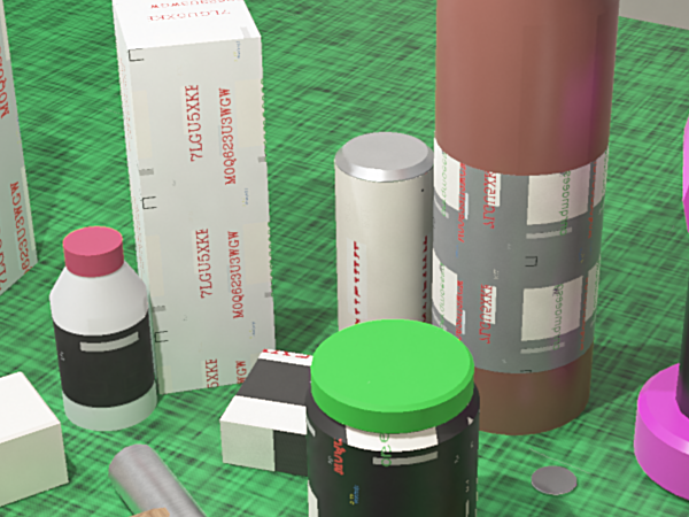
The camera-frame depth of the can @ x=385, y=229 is 84cm.
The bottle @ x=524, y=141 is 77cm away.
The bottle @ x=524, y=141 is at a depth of 77cm.
